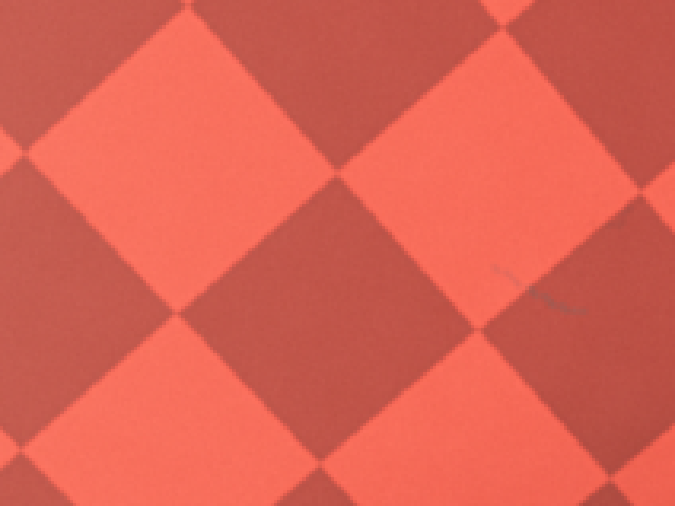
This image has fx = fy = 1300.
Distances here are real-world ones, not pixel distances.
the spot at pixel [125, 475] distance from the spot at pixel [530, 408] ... 3.4 cm
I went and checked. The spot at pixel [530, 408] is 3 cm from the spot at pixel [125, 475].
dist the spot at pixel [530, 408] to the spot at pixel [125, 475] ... 3 cm
